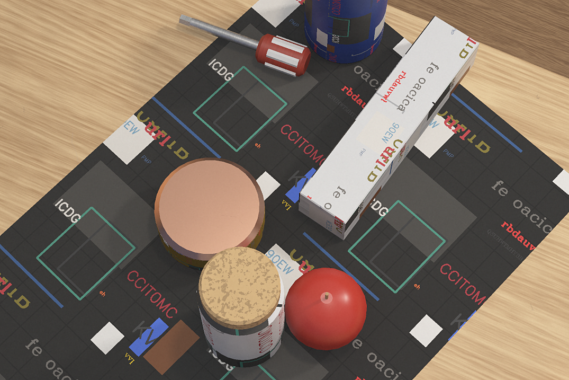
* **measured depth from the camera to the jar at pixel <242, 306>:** 897 mm
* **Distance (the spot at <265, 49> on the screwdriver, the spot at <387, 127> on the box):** 124 mm
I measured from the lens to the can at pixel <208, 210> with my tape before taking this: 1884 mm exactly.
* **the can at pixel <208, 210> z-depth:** 1884 mm
